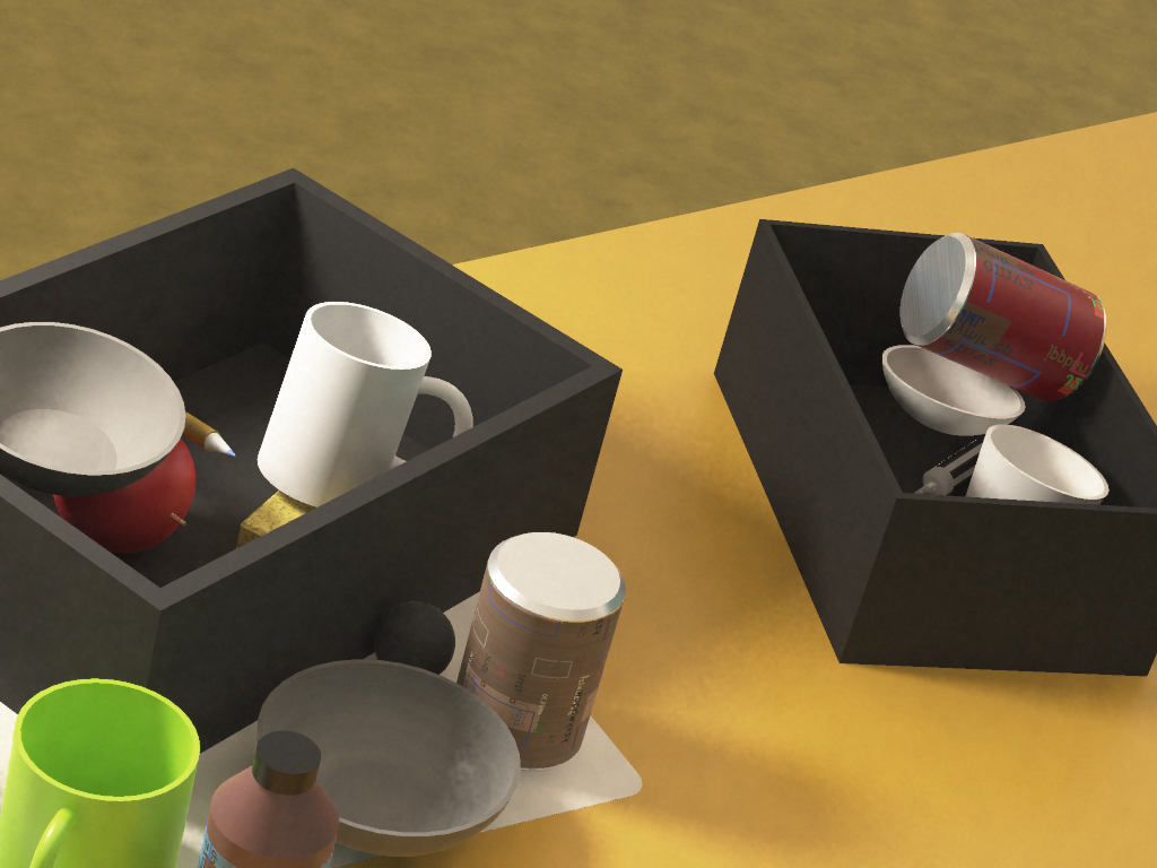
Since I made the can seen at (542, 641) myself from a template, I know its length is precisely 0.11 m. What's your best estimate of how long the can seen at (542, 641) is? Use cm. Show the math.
True size: about 11.0 cm, as given
So the length is 11.0 cm.
